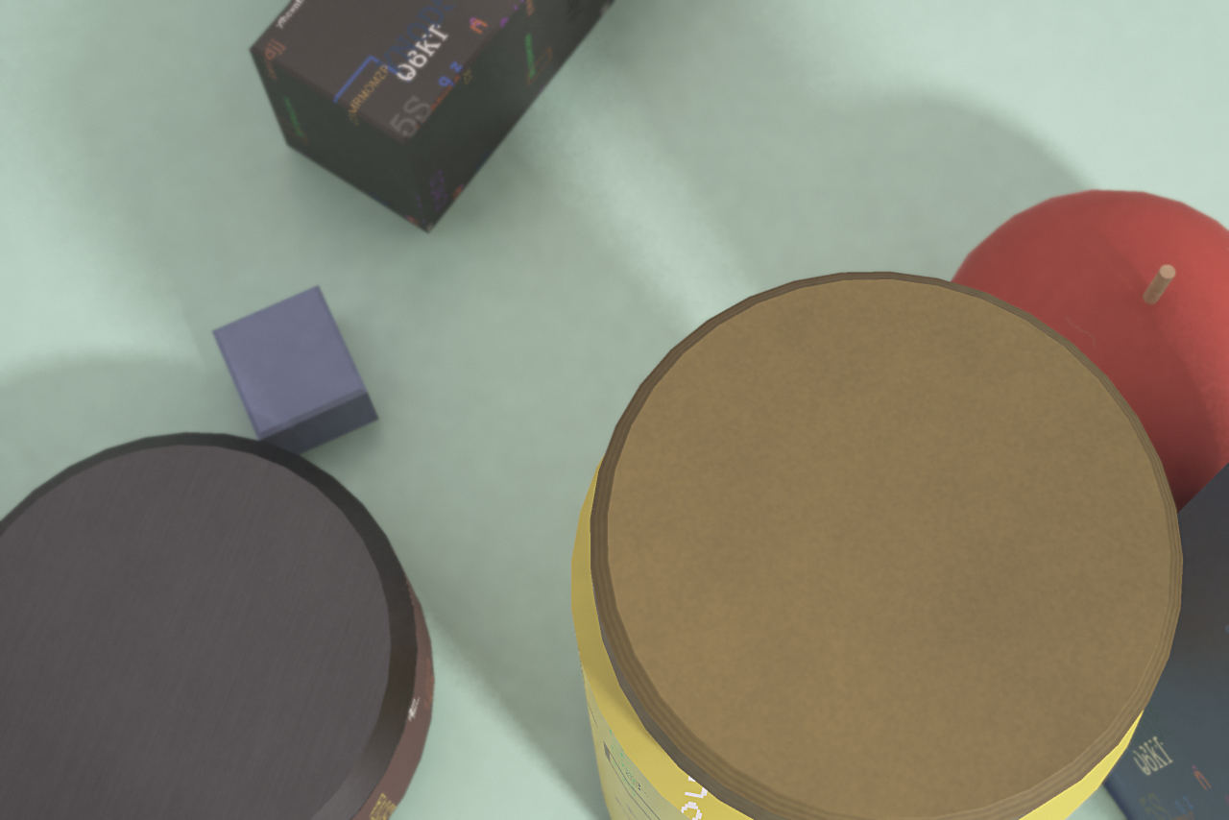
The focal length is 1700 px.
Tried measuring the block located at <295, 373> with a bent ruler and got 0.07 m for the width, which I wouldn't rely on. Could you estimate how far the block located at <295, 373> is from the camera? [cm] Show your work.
Real size ≈ 2.3 cm
Edge pixels: (241, 398), (349, 352)
Size in the image = √((349 − 241)² + (398 − 352)²) = 117 px
Depth = focal length × real size ÷ size in the image = 1700 × 2.3 ÷ 117 = 33.4 cm
